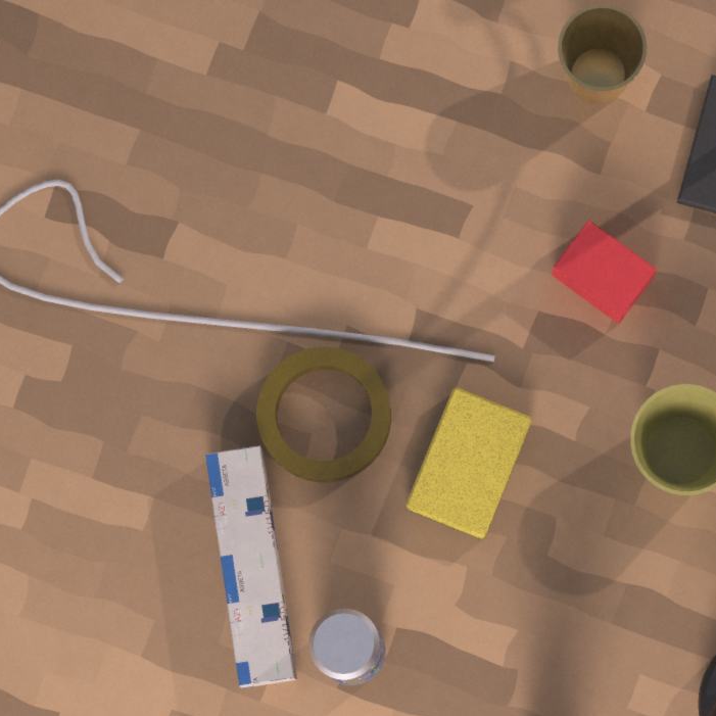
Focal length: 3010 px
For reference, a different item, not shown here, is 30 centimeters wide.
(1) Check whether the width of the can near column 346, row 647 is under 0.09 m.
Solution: Yes.
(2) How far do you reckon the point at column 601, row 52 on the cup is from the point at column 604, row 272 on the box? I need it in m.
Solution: 0.19 m.
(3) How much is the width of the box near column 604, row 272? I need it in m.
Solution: 0.07 m.
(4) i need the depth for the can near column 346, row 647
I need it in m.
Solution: 2.24 m.
